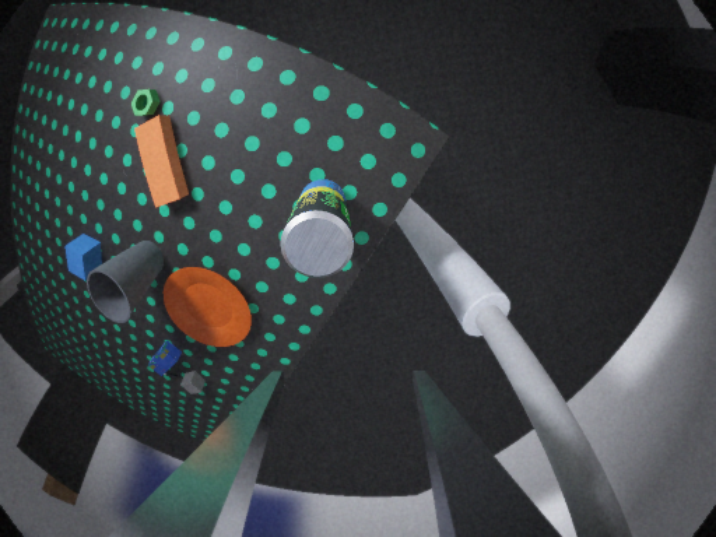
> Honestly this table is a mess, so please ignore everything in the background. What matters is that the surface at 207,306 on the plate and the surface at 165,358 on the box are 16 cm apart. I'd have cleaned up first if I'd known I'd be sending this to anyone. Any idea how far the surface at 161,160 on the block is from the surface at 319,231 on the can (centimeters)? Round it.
~23 cm
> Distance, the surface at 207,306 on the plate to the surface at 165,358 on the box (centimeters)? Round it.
16 cm
